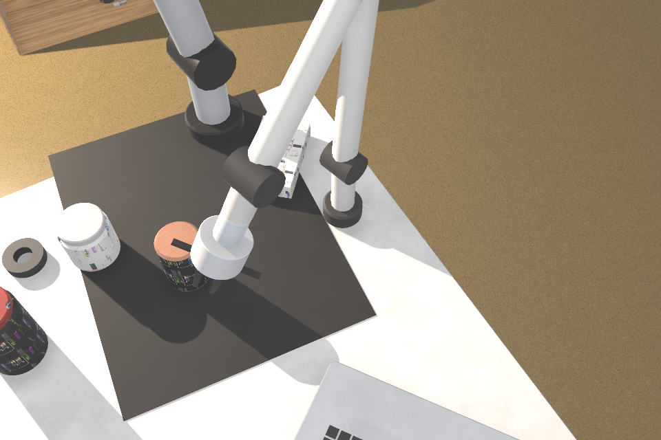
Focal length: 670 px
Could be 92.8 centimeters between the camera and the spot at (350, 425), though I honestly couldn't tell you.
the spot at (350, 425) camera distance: 99.5 centimeters
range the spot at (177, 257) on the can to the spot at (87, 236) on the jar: 16 centimeters
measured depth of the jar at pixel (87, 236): 107.6 centimeters
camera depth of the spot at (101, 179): 125.8 centimeters
